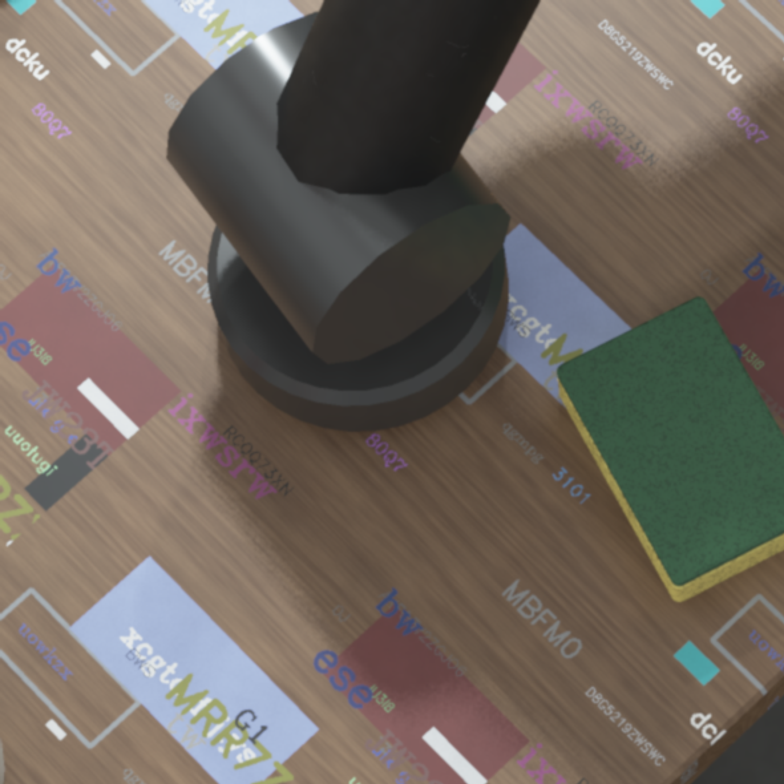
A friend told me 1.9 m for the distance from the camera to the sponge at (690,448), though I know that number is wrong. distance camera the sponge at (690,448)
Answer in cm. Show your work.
Actual size ~ 9.3 cm
Opposite edges: (626, 332), (754, 563)
Size in the image = sqrt((754 - 626)**2 + (563 - 332)**2) = 264 px
Focal length ~ 3700 px
Distance = focal length * actual size / size in the image = 3700 * 9.3 / 264 = 130.3 cm
